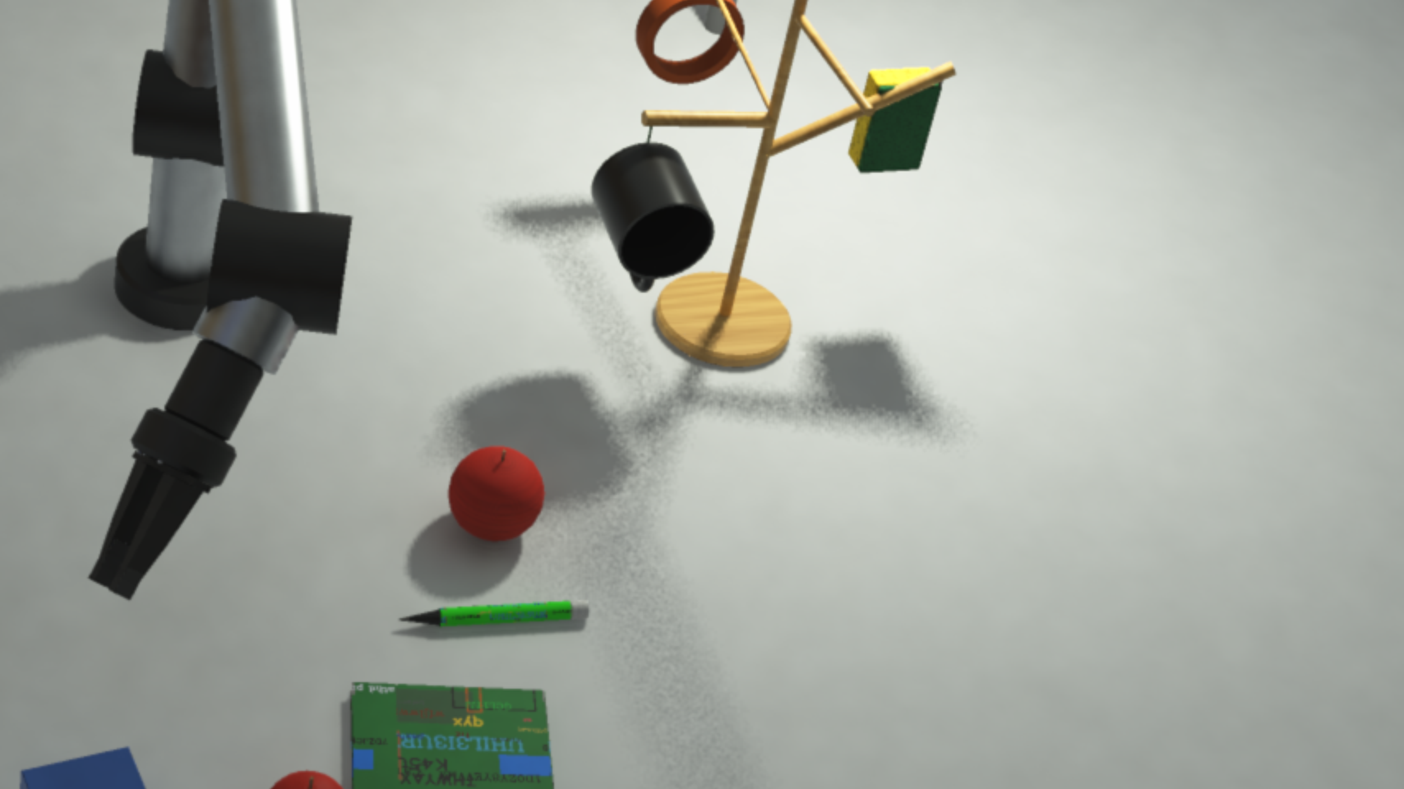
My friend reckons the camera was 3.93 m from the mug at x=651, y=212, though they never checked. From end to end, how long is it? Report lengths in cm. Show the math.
Distance from the camera ≈ 224.3 cm
Edge pixels: (623, 150), (681, 272)
Size in the image = sqrt((681 - 623)^2 + (272 - 150)^2) = 135 px
Focal length ≈ 2720 px
Physical size = distance from the camera * size in the image / focal length = 224.3 * 135 / 2720 = 11.1 cm
